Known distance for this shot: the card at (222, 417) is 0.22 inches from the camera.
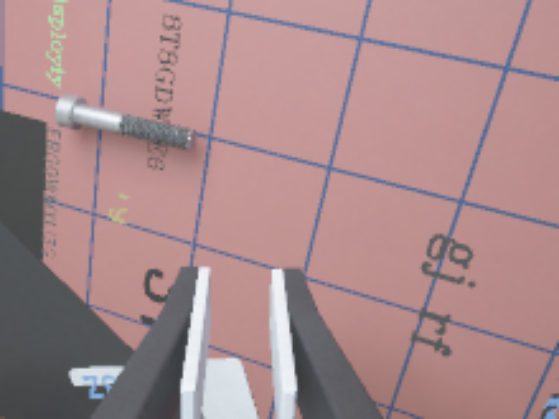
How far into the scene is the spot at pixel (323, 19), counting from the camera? 6.7 inches
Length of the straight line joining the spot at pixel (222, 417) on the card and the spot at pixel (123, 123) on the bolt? 5.2 inches
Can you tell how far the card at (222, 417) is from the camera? That 0.22 inches doesn't fit this picture. I'd estimate 9.4 inches.
